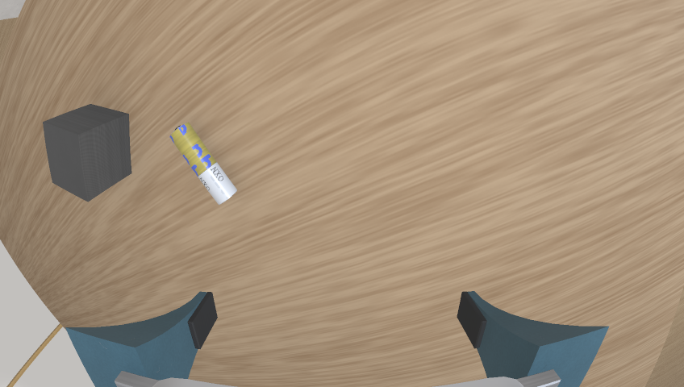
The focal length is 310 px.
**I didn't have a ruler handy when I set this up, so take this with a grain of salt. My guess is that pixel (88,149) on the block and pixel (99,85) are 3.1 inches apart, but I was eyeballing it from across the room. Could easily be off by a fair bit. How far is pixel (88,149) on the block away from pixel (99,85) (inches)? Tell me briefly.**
About 2.3 inches.

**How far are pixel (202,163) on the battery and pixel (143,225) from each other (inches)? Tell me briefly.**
Just about 4 inches.

